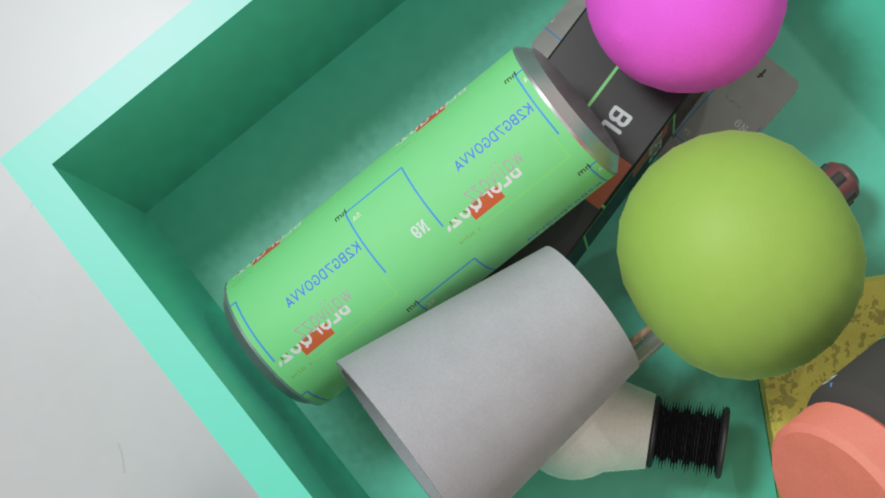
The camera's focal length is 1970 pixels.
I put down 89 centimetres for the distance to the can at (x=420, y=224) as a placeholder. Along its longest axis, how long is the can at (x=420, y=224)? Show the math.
Depth ≈ 64.3 cm
Edge pixels: (251, 361), (581, 97)
Apparent size = √((581 − 251)² + (361 − 97)²) = 423 px
Real size = depth × apparent size / focal length = 64.3 × 423 / 1970 = 13.8 cm
